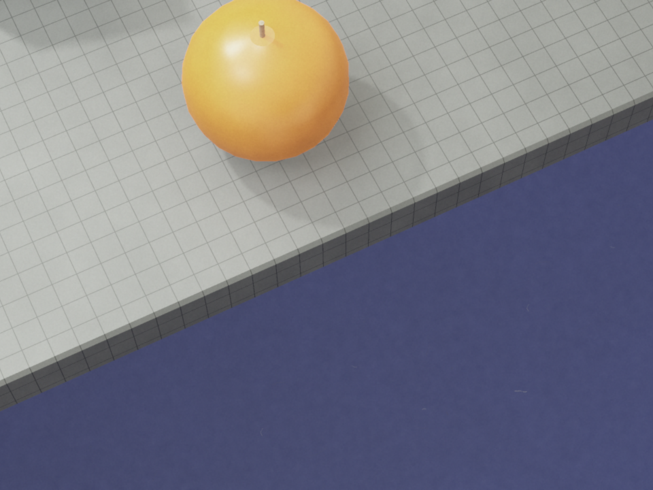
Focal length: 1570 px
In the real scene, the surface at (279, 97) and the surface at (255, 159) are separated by 4.1 cm, point to point.
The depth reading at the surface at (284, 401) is 151.4 cm.
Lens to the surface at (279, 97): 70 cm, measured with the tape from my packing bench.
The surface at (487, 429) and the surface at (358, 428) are 12.4 cm apart.
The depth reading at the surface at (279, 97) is 70 cm.
